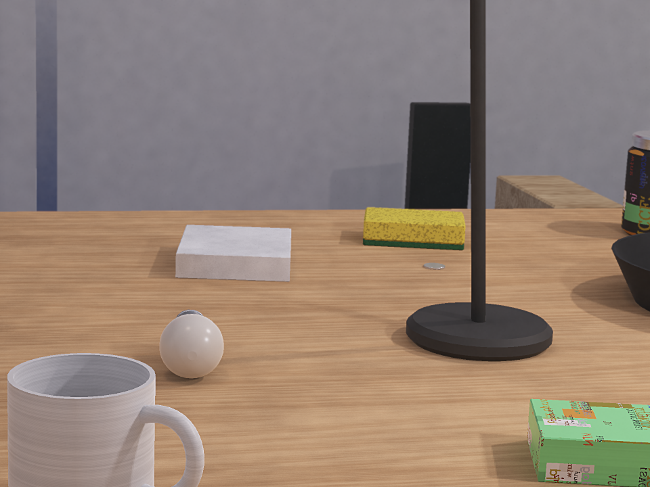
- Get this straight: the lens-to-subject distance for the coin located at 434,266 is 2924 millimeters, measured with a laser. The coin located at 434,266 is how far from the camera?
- 2924 millimeters
